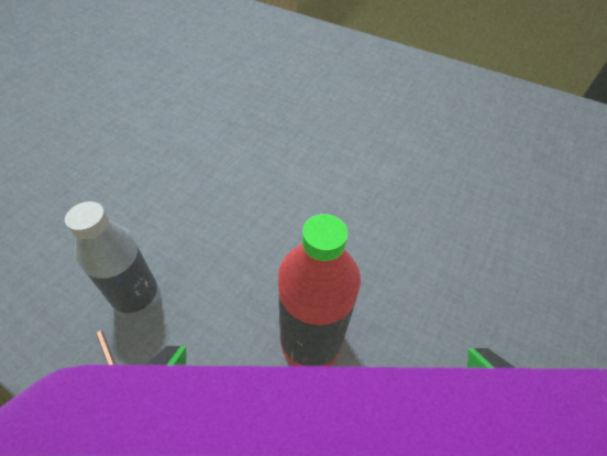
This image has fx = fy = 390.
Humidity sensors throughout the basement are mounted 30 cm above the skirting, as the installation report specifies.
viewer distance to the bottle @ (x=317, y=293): 28 cm
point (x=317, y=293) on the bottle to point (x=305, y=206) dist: 26 cm
